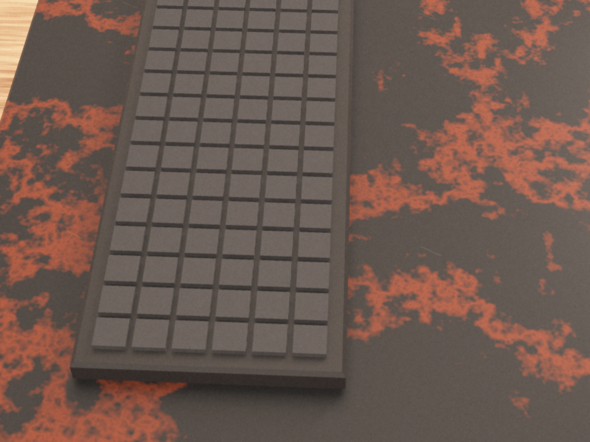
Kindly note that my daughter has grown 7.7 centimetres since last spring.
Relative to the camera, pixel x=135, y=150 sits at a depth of 60.9 centimetres.
